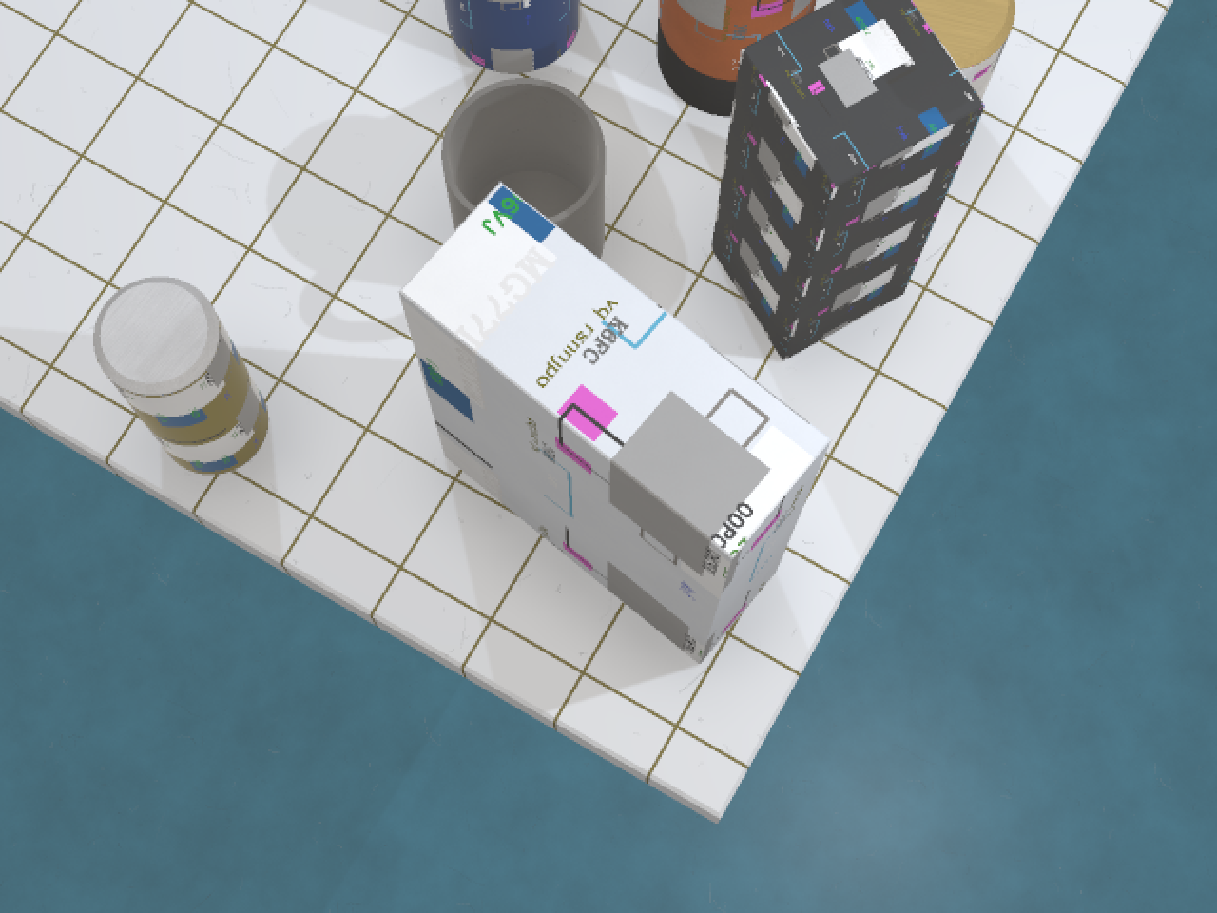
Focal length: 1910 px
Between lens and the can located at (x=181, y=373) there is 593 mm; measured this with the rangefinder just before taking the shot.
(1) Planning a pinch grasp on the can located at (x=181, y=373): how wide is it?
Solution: 37 mm
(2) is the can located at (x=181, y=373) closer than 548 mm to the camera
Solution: nope
